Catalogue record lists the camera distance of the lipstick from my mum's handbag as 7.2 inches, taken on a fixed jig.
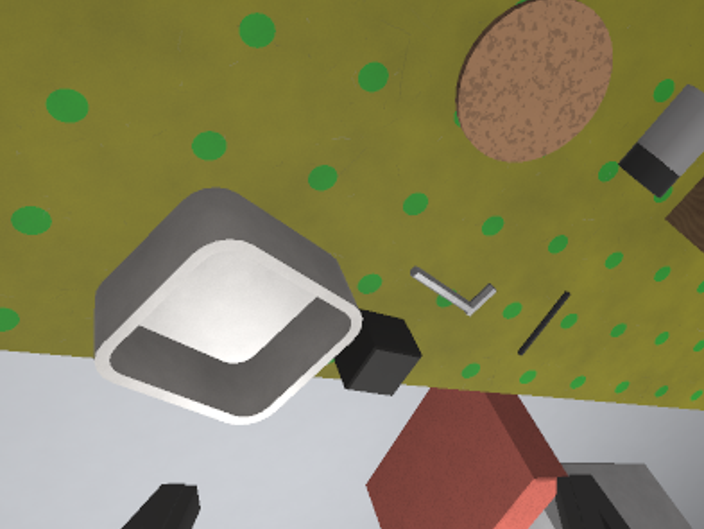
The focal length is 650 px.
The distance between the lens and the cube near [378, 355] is 14.8 inches.
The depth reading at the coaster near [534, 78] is 12.8 inches.
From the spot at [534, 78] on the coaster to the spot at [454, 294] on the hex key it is 5.7 inches.
